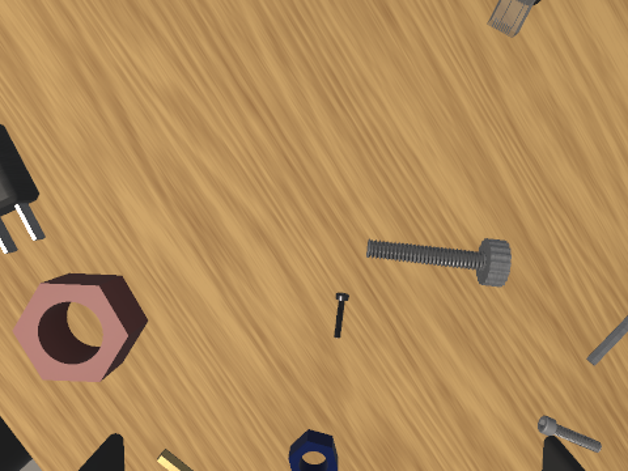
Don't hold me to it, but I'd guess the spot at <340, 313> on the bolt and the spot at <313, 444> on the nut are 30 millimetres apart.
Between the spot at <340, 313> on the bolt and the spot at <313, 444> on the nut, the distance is 56 millimetres.
